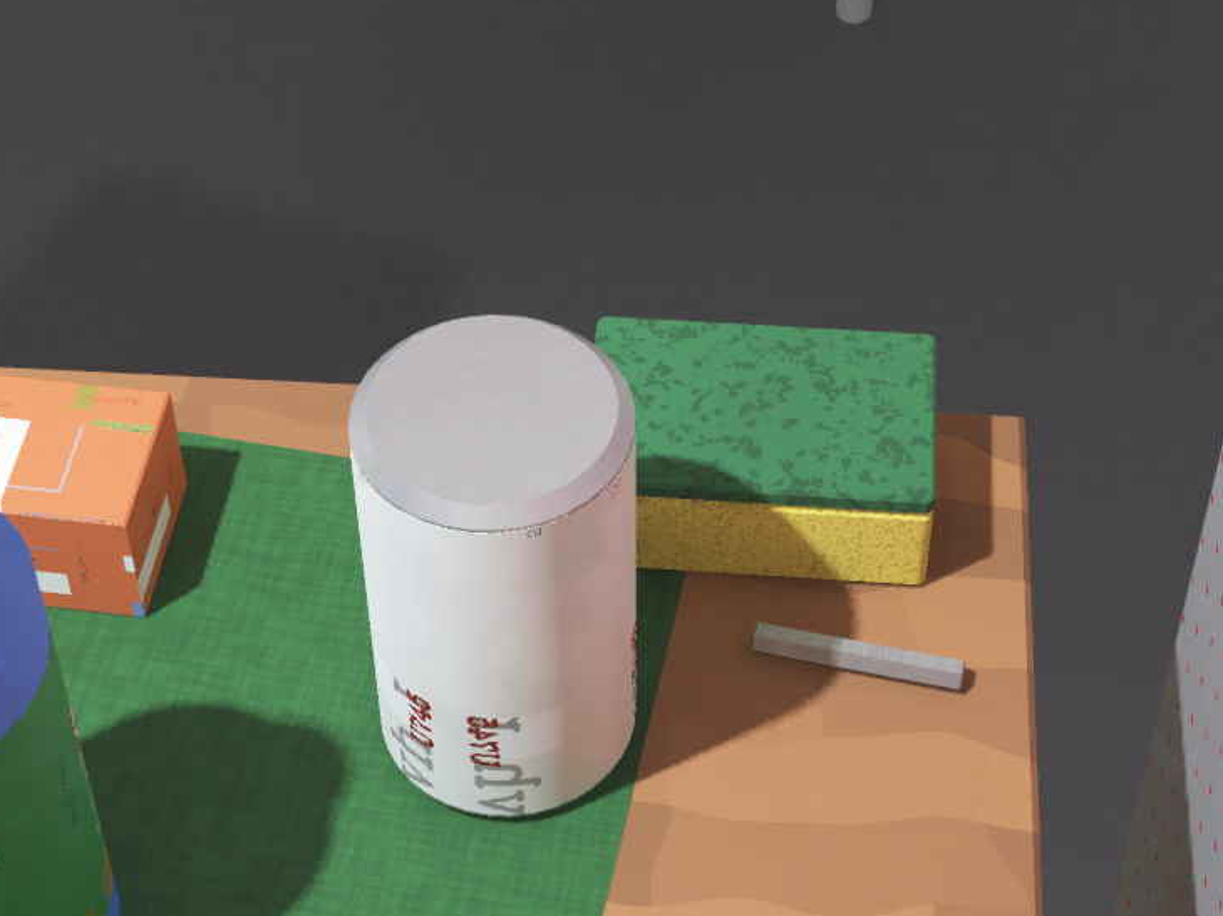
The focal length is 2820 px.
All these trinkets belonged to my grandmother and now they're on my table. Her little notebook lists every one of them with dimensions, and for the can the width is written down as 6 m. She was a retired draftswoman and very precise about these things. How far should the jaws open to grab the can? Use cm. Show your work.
6 m can't be right, so I'll go by the picture.
Depth ~ 66.2 cm
Opposite edges: (364, 566), (635, 566)
Span in pixels = 635 - 364 = 271 px
Actual span = depth * span in pixels / focal length = 66.2 * 271 / 2820 = 6.4 cm
